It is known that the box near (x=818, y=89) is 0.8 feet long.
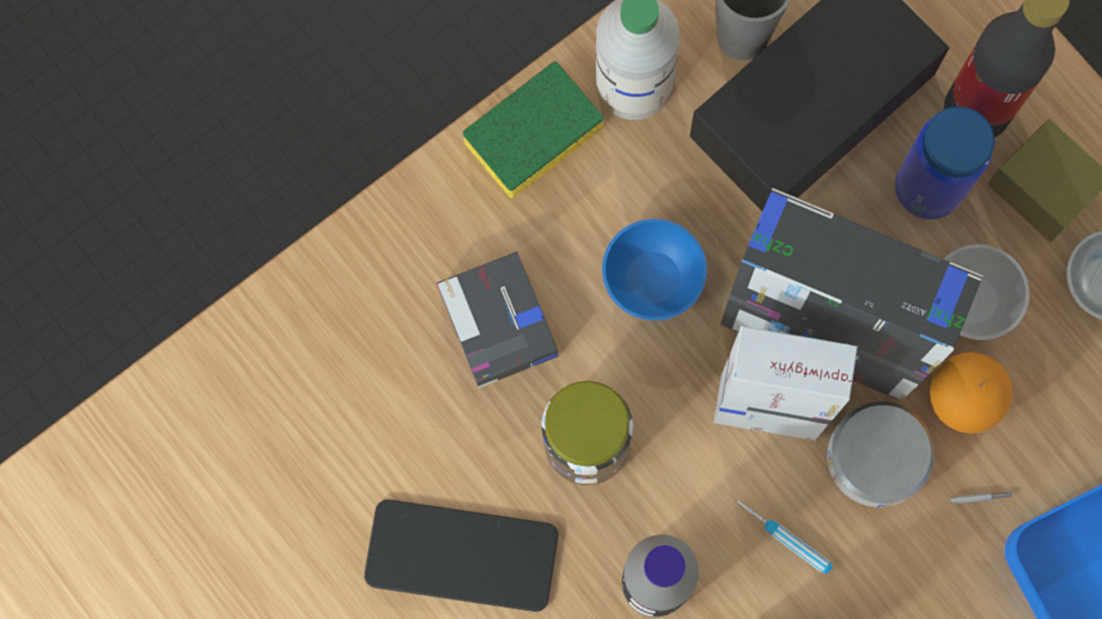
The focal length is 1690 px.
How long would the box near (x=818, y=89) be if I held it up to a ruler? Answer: 0.8 feet
